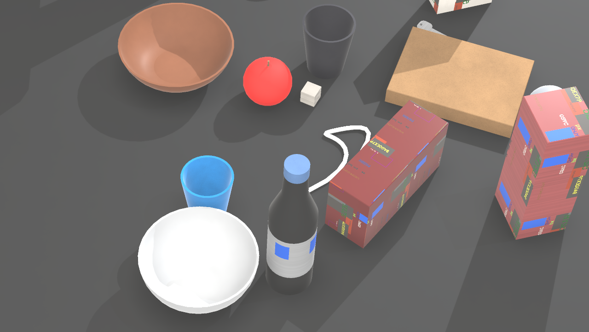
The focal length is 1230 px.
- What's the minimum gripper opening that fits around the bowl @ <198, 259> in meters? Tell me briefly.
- 0.15 m wide.
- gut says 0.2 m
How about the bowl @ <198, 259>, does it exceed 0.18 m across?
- No.
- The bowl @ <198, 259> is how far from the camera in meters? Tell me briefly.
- Looks like 1.59 m.
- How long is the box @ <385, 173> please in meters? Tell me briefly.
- It's about 0.2 m long.
